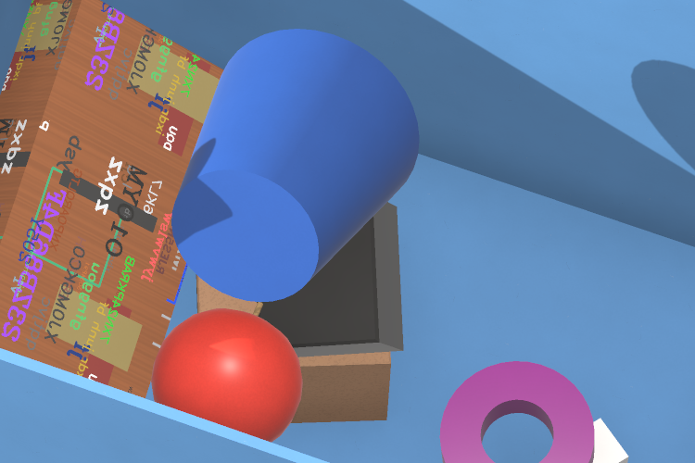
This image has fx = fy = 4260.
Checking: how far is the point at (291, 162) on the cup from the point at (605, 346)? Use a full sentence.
The point at (291, 162) on the cup and the point at (605, 346) are 0.9 feet apart.
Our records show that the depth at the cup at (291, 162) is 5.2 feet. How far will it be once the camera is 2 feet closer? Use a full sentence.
That comes to 3.2 feet.
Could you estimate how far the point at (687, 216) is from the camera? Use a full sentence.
The point at (687, 216) has a depth from the camera of 5.9 feet.
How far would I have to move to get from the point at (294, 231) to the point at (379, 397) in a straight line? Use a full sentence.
The distance from the point at (294, 231) to the point at (379, 397) is 0.6 feet.
